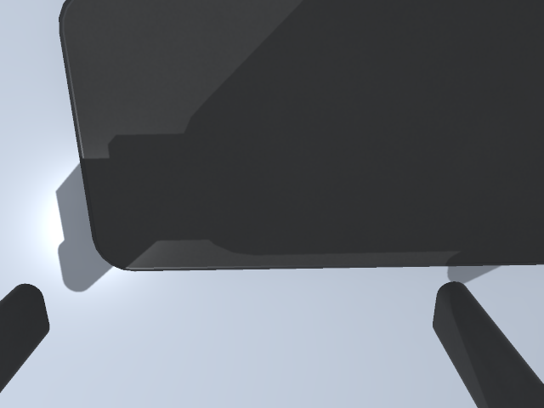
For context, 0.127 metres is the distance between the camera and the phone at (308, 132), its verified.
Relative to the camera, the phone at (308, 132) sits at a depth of 0.127 metres.
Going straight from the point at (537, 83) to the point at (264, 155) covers 0.081 metres.
